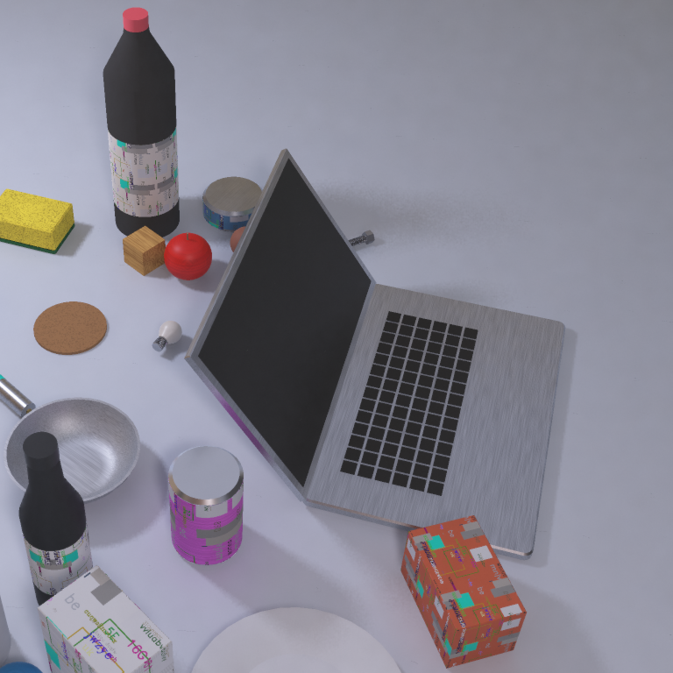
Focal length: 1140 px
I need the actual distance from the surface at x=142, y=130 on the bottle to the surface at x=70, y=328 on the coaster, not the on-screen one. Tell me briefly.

Around 0.9ft, point to point.

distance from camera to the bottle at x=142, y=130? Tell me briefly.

Maybe 4.6ft.

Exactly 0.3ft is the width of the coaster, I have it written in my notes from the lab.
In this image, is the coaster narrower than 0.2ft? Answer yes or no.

no

